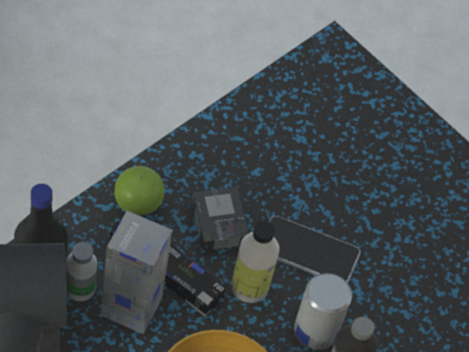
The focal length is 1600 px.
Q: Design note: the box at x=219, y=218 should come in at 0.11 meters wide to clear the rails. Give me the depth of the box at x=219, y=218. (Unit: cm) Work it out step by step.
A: True size ≈ 7.4 cm
Edge pixels: (197, 223), (243, 212)
Size in the image = sqrt((243 - 197)^2 + (223 - 212)^2) = 47 px
Distance = focal length * true size / size in the image = 1600 * 7.4 / 47 = 251.9 cm
